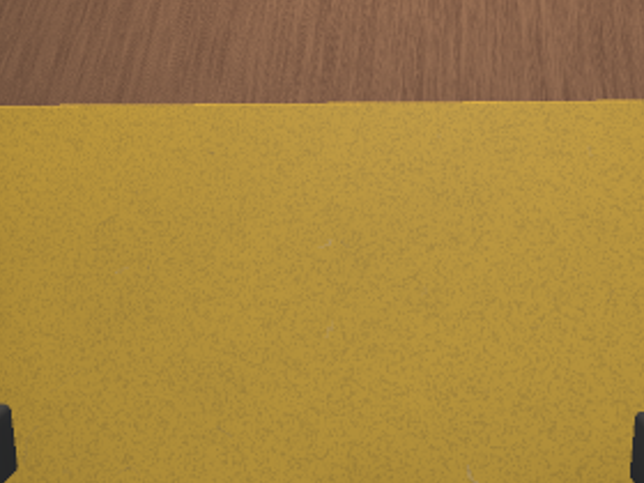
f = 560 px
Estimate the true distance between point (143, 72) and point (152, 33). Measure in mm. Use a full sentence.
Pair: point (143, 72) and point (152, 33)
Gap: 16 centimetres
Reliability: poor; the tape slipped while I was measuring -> Going straight from point (143, 72) to point (152, 33) covers 90 mm.
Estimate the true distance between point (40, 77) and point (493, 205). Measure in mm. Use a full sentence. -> Point (40, 77) and point (493, 205) are 1143 mm apart.
